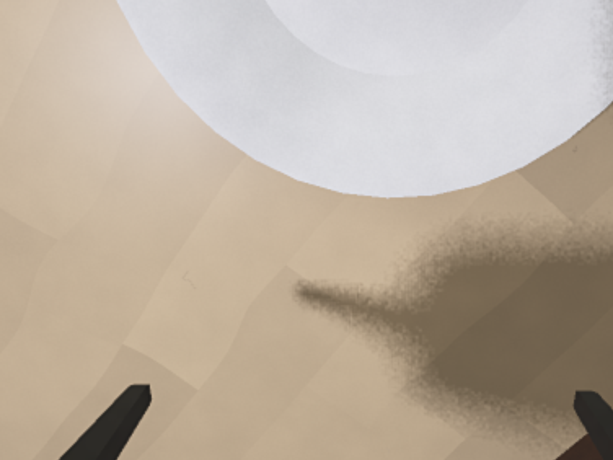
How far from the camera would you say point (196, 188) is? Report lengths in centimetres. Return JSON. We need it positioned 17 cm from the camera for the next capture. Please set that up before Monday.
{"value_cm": 17.5}

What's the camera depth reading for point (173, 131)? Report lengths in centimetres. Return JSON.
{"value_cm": 17}

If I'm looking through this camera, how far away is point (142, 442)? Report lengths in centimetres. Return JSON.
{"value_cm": 21.8}

